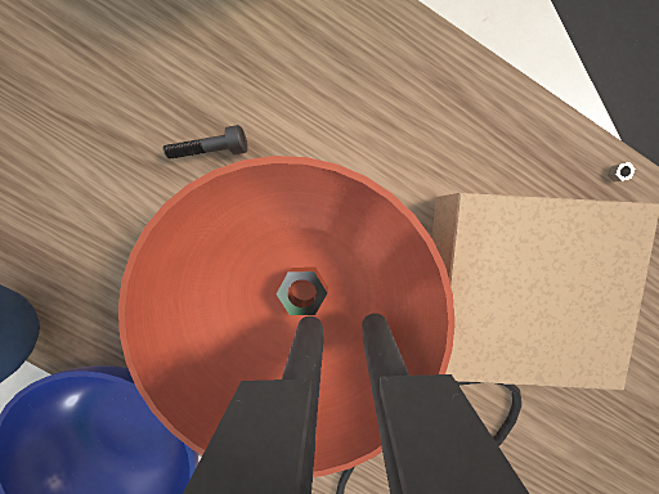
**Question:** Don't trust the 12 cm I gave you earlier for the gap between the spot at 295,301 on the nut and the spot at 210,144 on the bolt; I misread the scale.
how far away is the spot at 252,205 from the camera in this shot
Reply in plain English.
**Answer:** The spot at 252,205 sits about 14.1 cm away.

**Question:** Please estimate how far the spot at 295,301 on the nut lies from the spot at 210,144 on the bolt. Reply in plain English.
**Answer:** approx 10.2 cm

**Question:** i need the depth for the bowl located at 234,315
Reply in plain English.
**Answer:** The bowl located at 234,315 sits about 16.5 cm away.

